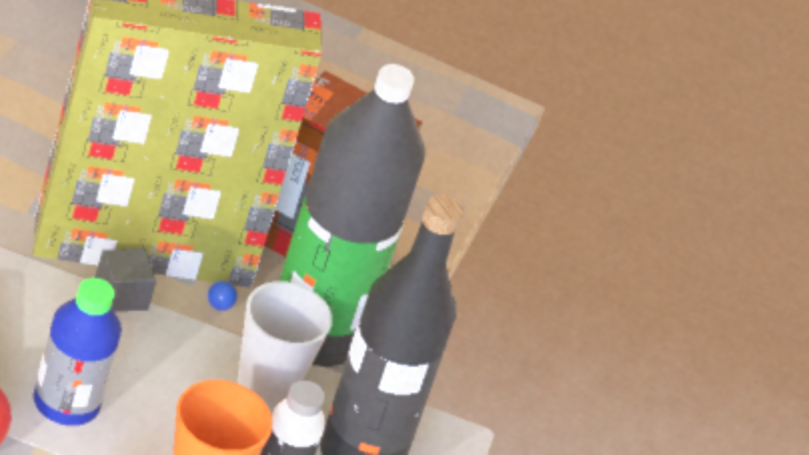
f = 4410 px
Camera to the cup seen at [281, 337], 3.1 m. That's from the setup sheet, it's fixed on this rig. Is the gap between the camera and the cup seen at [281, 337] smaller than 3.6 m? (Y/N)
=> Y
